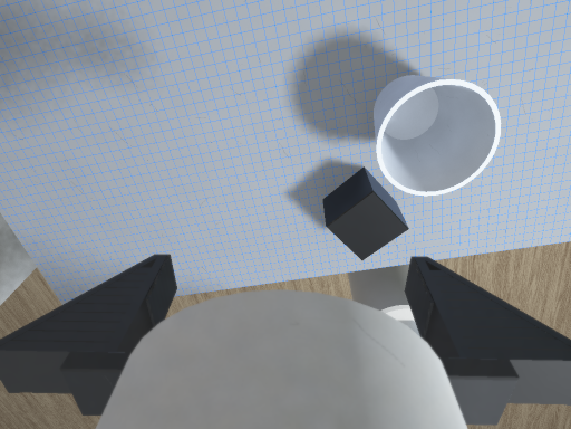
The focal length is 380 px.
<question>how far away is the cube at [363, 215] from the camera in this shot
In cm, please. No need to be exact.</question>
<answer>~30 cm.</answer>
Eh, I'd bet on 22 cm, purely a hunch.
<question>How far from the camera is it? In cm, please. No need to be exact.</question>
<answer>~30 cm.</answer>
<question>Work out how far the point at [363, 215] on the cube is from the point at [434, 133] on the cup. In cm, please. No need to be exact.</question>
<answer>~8 cm.</answer>
